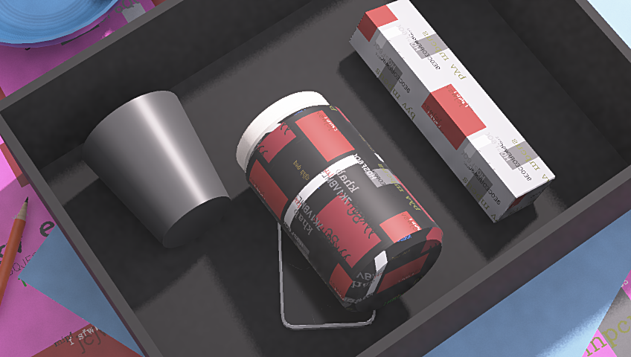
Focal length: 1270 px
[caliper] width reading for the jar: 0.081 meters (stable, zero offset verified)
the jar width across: 0.081 meters
